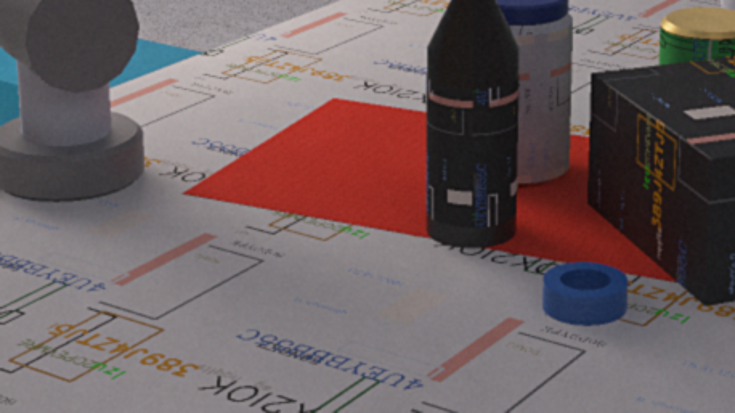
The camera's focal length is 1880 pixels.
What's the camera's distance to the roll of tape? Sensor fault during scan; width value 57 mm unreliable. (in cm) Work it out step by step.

Real size ≈ 5.1 cm
Endpoints: (543, 294), (626, 294)
Size in the image = 626 - 543 = 83 px
Distance = focal length * real size / size in the image = 1880 * 5.1 / 83 = 115.5 cm
